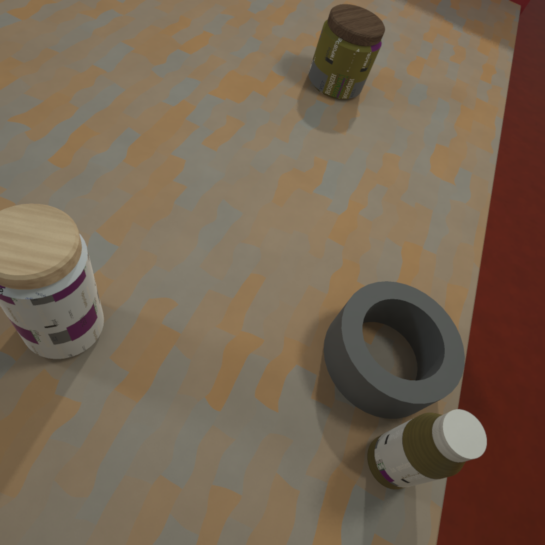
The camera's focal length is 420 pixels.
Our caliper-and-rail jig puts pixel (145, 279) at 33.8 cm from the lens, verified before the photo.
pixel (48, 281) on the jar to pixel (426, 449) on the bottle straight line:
22.3 cm
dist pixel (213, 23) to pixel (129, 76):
16.9 cm
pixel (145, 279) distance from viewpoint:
33.8 cm
